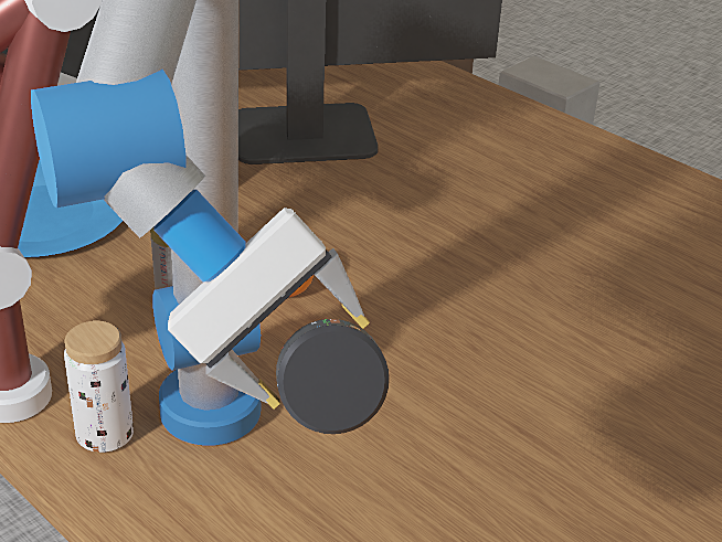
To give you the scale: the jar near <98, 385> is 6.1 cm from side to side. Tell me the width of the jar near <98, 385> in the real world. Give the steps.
Physical size ≈ 6.1 cm (as stated)
There's nothing to calculate: the width is 6.1 cm.
